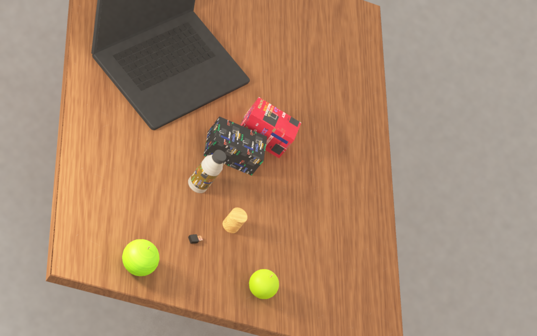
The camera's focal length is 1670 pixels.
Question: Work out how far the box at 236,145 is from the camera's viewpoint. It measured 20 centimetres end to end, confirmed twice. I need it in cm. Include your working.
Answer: Actual size ≈ 20.0 cm (given)
Endpoints: (207, 134), (263, 157)
Apparent size = √((263 - 207)² + (157 - 134)²) = 61 px
Distance = focal length · actual size / apparent size = 1670 · 20.0 / 61 = 547.5 cm
